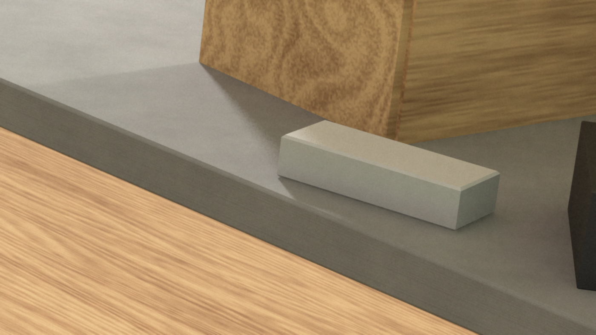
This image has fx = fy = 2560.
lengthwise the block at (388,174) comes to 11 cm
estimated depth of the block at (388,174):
123 cm.
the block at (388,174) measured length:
11 cm.
